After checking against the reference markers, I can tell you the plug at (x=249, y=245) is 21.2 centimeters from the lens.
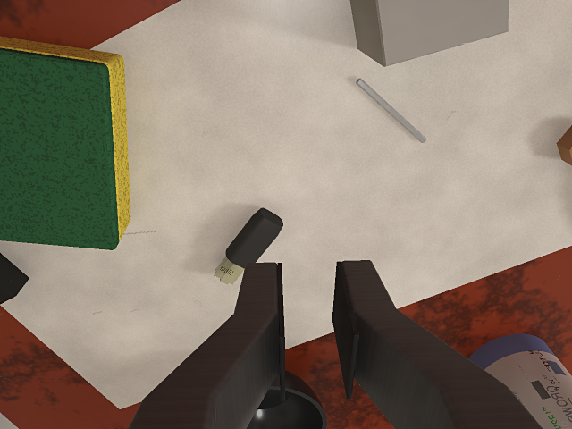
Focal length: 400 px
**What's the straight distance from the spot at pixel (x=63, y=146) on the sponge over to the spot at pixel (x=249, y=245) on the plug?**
approximately 9.8 centimeters

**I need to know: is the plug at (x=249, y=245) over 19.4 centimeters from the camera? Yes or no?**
yes

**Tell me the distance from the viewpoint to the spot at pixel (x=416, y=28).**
approximately 13.4 centimeters

